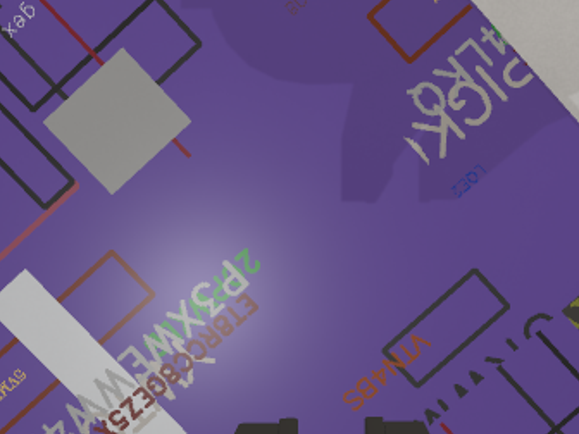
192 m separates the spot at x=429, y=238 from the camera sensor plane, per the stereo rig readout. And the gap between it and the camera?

I think there's been a mix-up: it looks like 192 mm, not 192 m.

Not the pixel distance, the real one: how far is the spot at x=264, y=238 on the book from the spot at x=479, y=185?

49 mm

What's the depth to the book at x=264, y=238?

193 mm

